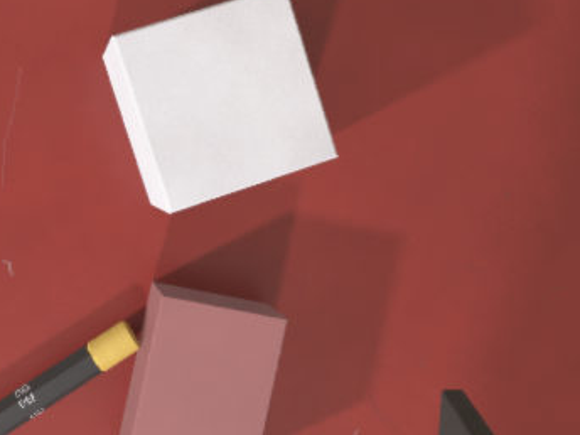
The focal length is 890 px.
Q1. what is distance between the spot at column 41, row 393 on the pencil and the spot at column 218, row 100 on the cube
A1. 0.104 m

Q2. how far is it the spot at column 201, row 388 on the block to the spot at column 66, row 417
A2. 0.049 m

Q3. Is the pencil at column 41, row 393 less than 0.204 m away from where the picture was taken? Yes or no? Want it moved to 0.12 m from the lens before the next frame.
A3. no

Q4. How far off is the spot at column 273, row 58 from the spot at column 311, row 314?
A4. 0.093 m

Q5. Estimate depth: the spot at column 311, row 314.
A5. 0.289 m

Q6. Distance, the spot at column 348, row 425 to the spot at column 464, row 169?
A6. 0.092 m

